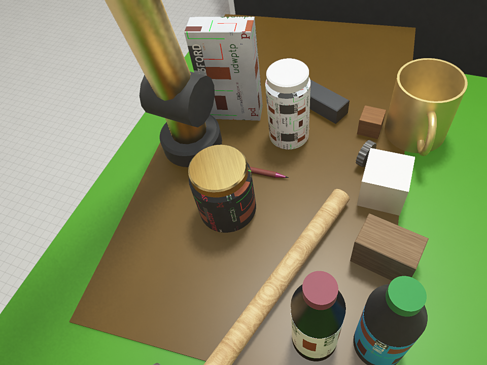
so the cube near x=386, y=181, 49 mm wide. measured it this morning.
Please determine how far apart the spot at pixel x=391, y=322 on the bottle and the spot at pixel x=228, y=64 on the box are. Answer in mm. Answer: 353 mm
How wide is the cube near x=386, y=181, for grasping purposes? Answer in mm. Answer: 49 mm
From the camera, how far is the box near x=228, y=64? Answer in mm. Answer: 523 mm
